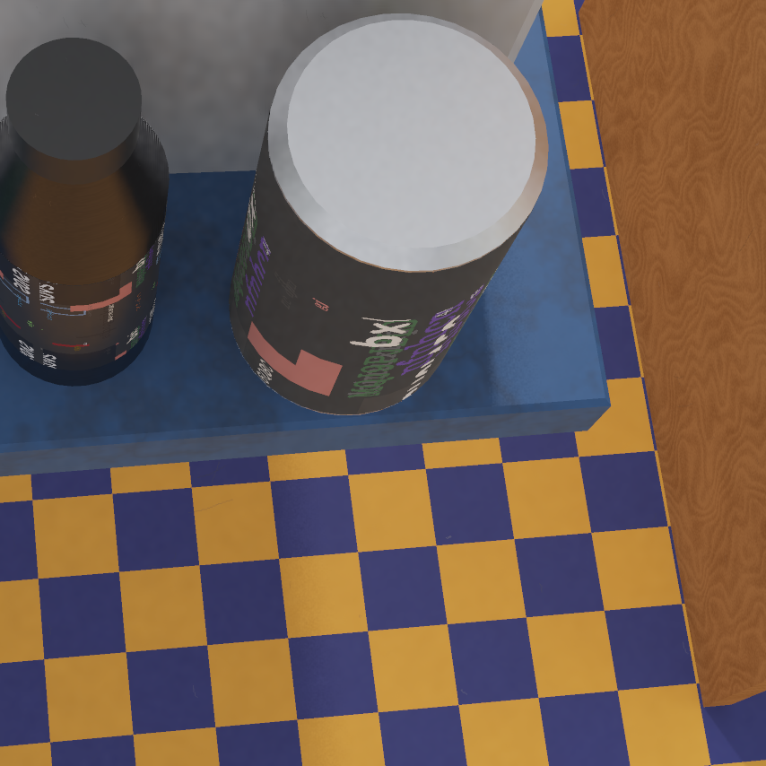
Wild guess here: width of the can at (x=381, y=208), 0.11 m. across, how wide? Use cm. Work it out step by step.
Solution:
Depth ~ 43.3 cm
Edge pixels: (259, 155), (494, 273)
Size in the image = sqrt((494 - 259)**2 + (273 - 155)**2) = 263 px
Focal length ~ 1830 px
Actual size = depth * size in the image / focal length = 43.3 * 263 / 1830 = 6.2 cm
